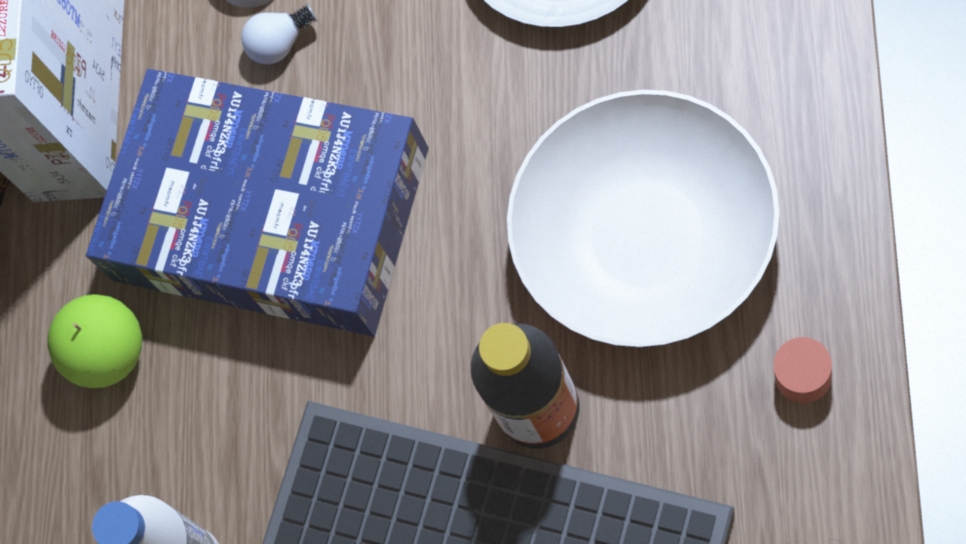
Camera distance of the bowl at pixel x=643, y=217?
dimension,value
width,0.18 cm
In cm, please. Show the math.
0.18 cm can't be right, so I'll go by the picture.
Physical span: about 18.2 cm
Opposite edges: (512, 253), (773, 182)
Apparent span = sqrt((773 - 512)^2 + (253 - 182)^2) = 270 px
Focal length: about 2040 px
Depth = focal length * physical span / apparent span = 2040 * 18.2 / 270 = 137.5 cm
